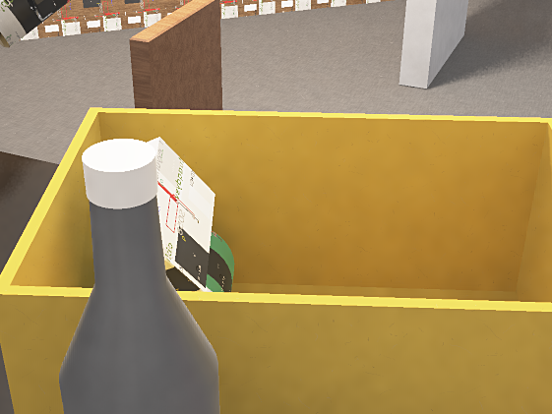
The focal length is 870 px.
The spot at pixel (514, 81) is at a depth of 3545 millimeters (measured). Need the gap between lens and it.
3545 millimeters

